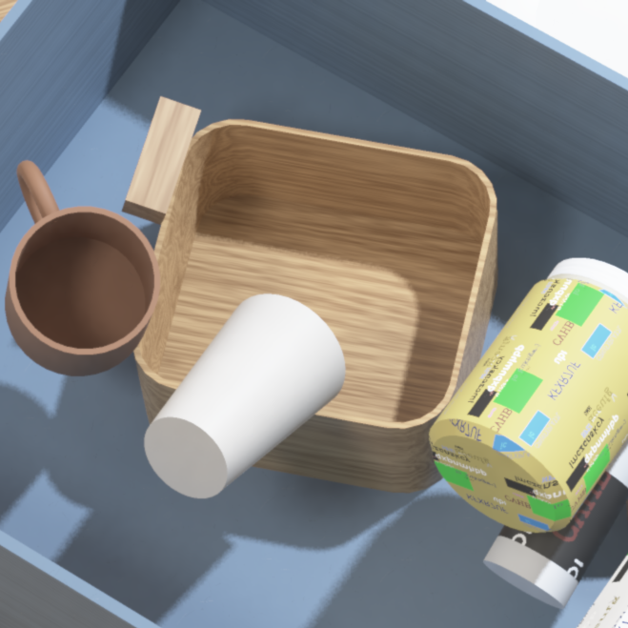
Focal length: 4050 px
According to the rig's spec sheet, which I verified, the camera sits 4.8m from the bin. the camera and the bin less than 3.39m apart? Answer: no
